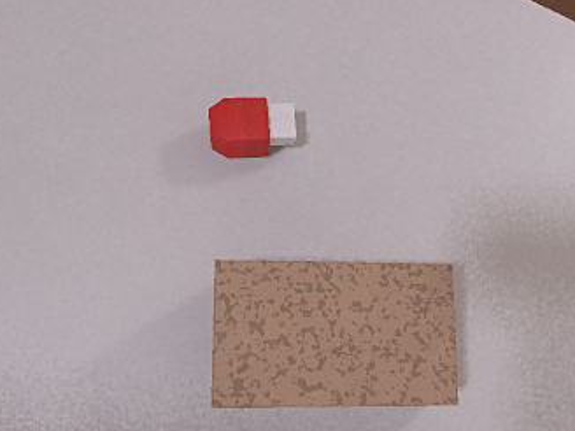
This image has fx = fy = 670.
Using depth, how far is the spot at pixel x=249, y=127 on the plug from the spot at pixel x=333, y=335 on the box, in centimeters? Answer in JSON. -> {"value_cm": 8.7}
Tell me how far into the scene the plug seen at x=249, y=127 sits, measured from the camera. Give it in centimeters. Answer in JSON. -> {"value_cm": 25.4}
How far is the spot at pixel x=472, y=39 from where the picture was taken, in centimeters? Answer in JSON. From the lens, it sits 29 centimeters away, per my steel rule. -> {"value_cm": 29}
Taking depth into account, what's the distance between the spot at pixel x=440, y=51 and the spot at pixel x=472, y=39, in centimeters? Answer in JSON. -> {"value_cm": 1.6}
